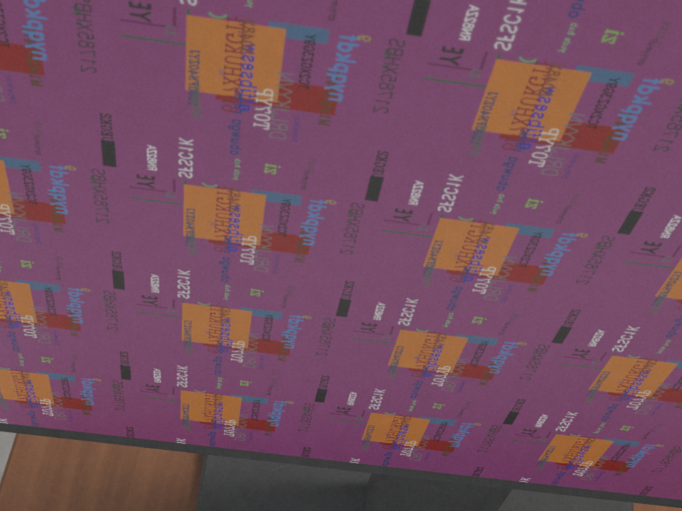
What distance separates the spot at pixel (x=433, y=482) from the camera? 555 mm.
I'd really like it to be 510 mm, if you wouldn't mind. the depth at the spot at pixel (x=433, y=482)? 555 mm or so.
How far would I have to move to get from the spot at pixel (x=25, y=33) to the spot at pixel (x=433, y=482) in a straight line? Close to 323 mm.
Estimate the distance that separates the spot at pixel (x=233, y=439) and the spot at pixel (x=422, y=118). My estimate is 229 mm.
